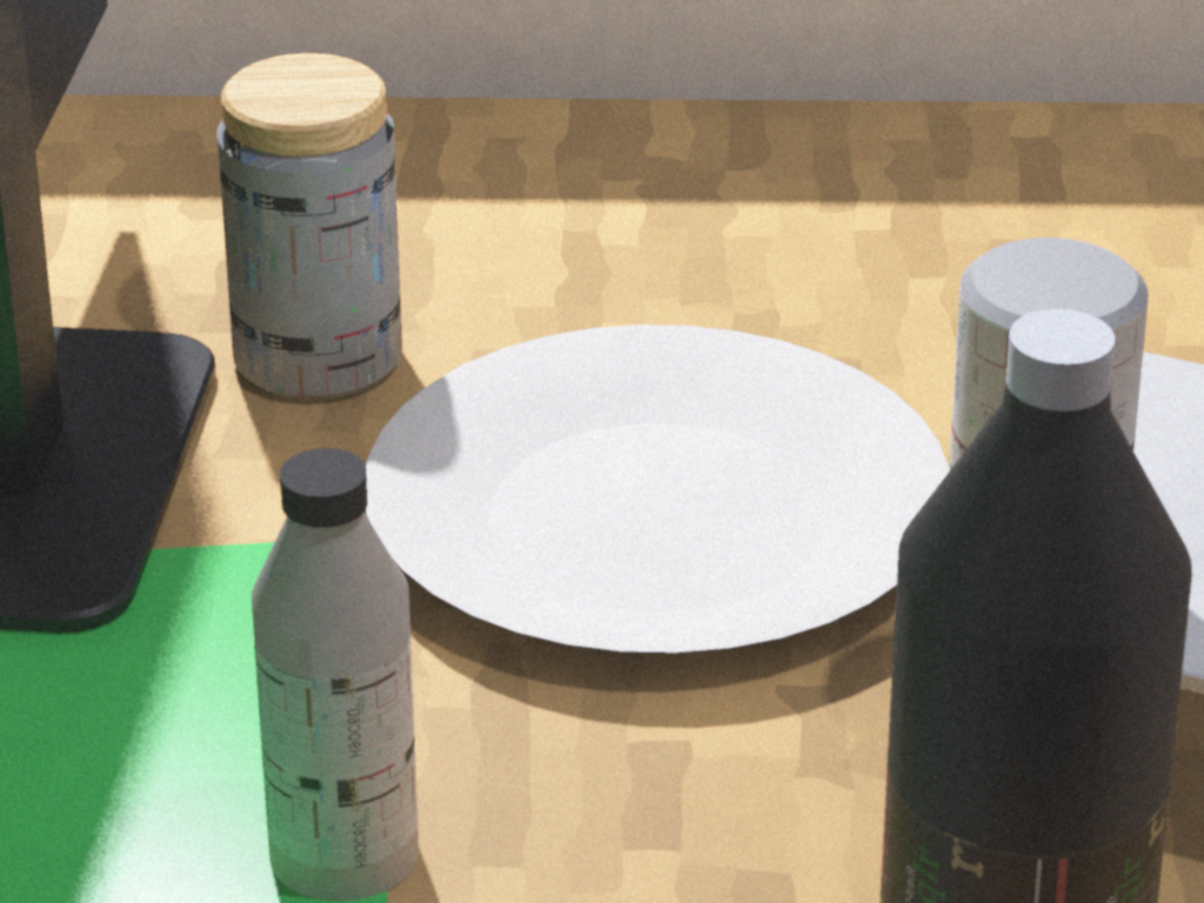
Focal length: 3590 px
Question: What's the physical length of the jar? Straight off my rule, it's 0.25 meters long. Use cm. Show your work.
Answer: Actual span = 25.0 cm (from the question)
Answer: 25.0 cm
